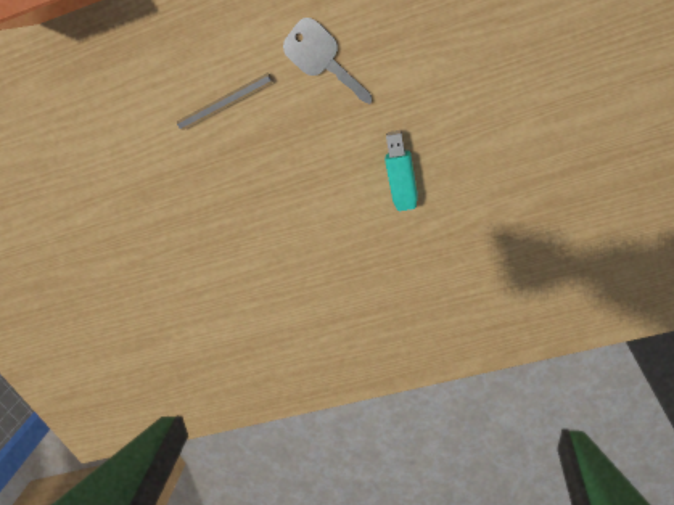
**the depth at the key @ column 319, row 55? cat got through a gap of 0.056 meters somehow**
0.261 meters

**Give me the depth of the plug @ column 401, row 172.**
0.274 meters

